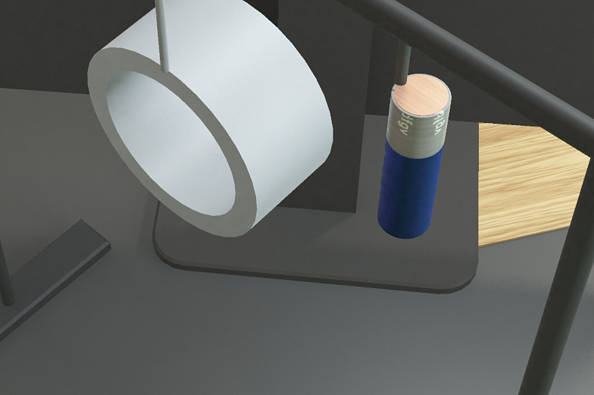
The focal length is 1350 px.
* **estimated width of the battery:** 1.8cm
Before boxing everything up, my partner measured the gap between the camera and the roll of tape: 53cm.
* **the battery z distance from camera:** 42.4cm
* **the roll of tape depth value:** 53cm
